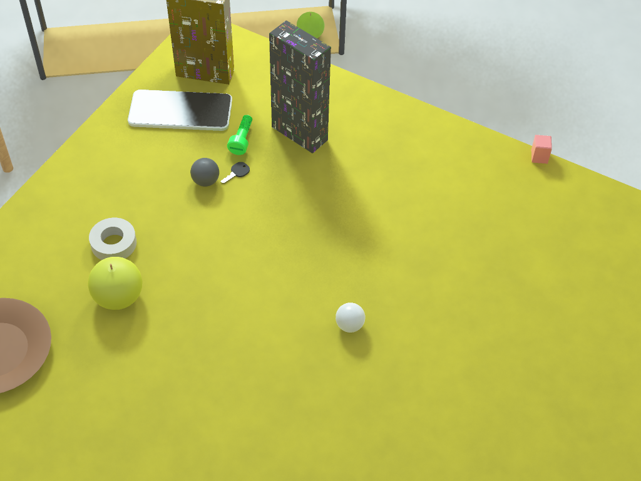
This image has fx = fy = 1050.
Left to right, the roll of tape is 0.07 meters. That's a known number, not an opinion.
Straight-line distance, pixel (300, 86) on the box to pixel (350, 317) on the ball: 0.39 meters.
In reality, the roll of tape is 0.07 meters wide.
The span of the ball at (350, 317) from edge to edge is 0.04 meters.
